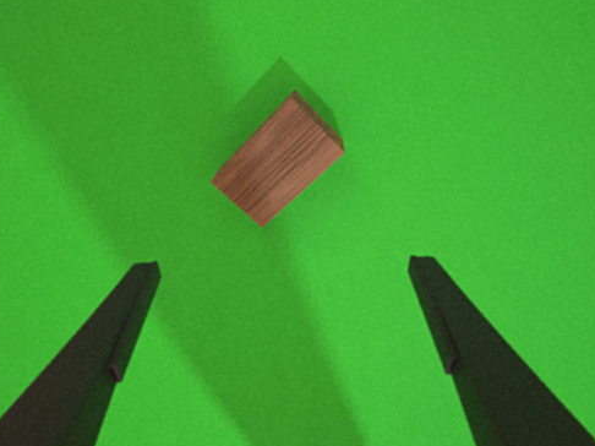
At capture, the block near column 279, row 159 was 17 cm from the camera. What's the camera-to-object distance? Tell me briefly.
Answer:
It's 17 cm, as stated.
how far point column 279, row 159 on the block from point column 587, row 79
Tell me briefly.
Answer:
Straight line: 12.9 cm.
